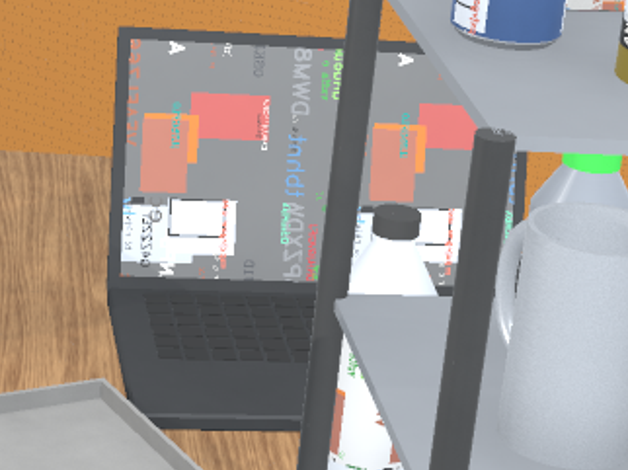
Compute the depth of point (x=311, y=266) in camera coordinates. 171.1 centimeters
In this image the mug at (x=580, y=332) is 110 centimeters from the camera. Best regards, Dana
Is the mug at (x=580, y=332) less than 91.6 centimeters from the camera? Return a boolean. False
